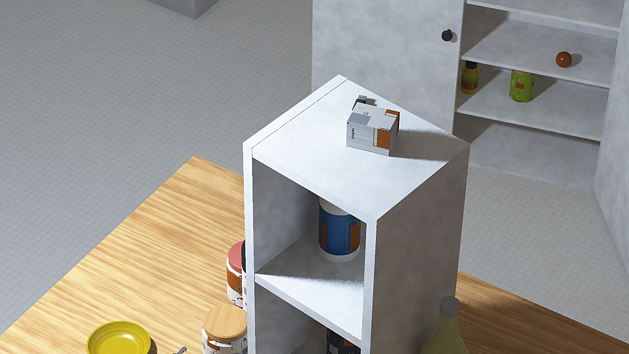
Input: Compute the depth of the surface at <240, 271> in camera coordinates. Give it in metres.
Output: approx. 2.71 metres
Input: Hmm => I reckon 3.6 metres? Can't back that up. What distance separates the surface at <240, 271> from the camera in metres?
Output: approx. 2.71 metres
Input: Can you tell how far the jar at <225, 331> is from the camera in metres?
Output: approx. 2.58 metres
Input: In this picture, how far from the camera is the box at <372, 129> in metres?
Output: approx. 2.25 metres
